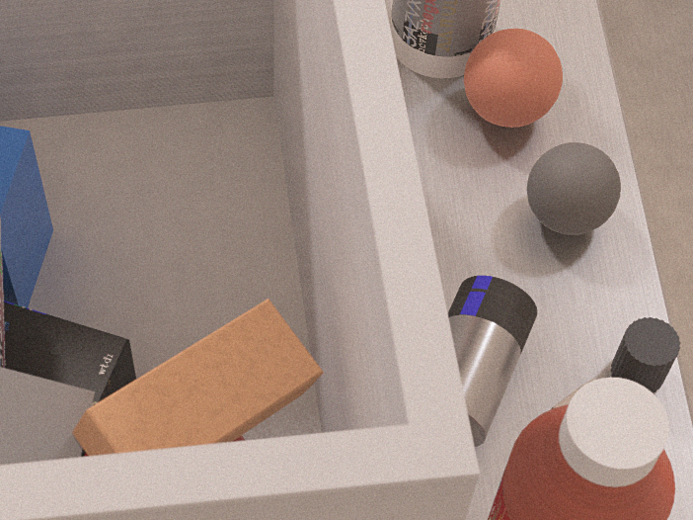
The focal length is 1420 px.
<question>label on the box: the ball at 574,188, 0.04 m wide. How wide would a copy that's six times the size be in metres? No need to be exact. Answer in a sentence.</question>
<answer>Going by the figure you gave, it's 0.24 m.</answer>
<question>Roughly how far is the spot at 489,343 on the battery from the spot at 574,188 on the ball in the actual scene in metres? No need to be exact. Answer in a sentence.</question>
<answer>I get 0.09 m.</answer>
